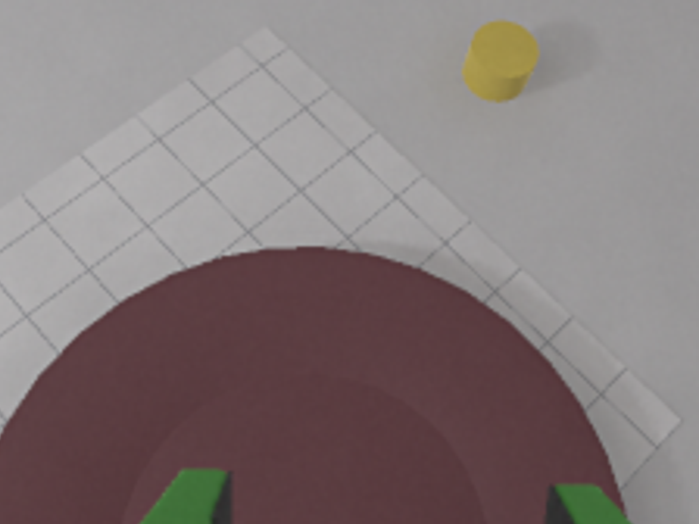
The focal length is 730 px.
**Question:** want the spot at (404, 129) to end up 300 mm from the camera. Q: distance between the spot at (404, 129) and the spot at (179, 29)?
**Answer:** 132 mm or so.

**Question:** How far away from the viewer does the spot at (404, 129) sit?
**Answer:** Maybe 385 mm.

